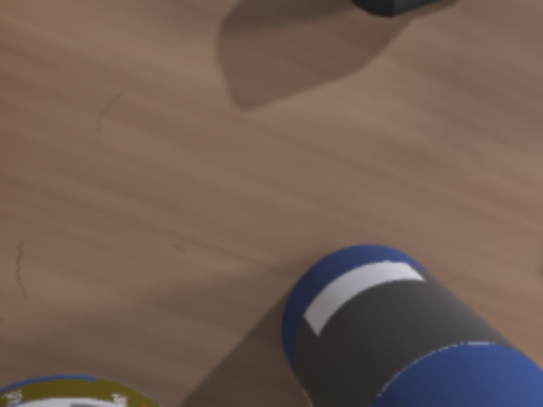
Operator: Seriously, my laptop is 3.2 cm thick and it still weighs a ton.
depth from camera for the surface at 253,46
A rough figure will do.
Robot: 21 cm
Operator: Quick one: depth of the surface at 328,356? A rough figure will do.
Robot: 19 cm
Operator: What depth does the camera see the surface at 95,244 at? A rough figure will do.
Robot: 21 cm
